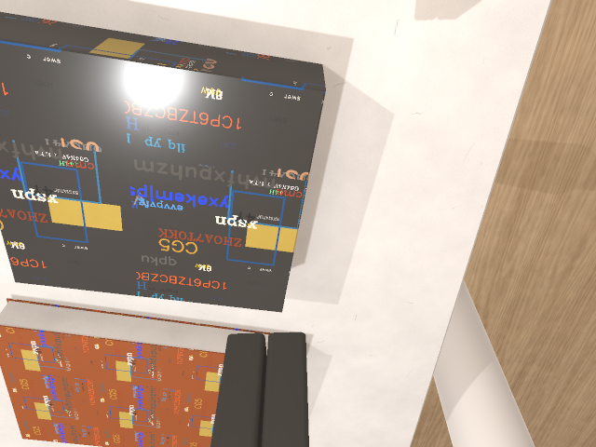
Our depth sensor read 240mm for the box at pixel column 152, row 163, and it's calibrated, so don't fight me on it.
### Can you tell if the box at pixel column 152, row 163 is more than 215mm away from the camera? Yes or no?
yes

